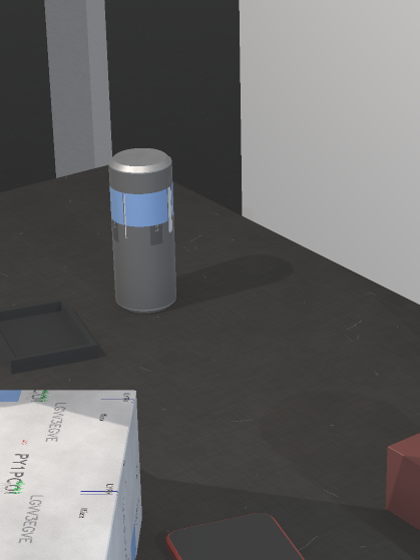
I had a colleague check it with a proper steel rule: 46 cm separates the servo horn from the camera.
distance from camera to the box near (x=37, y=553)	90 cm
